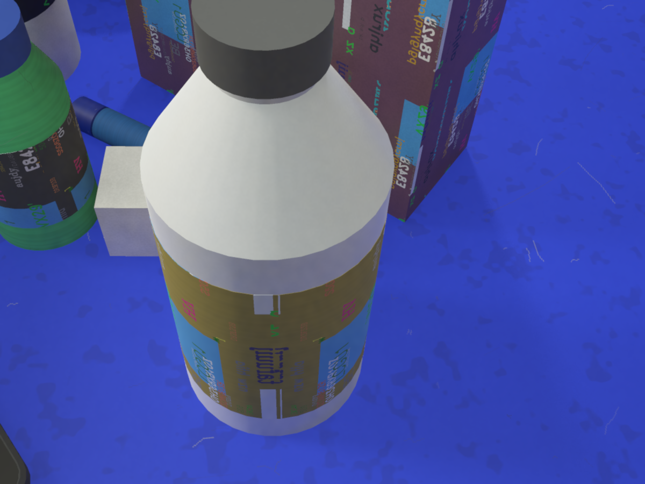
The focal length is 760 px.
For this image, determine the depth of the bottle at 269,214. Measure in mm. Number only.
173
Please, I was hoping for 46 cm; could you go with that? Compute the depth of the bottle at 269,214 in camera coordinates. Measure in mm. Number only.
173
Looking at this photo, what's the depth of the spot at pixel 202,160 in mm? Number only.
173
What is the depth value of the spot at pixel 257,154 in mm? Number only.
168
